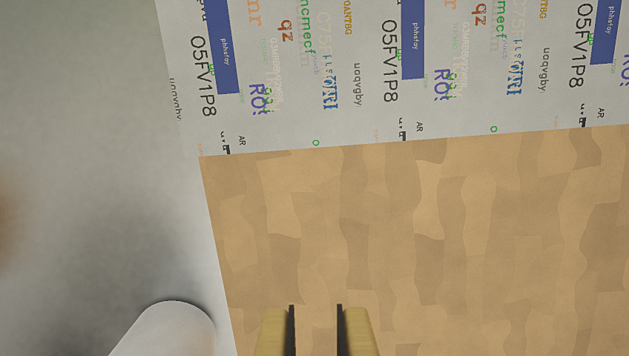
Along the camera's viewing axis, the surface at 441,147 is 0.317 m out.
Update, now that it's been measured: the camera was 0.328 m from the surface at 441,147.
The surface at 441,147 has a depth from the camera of 0.328 m.
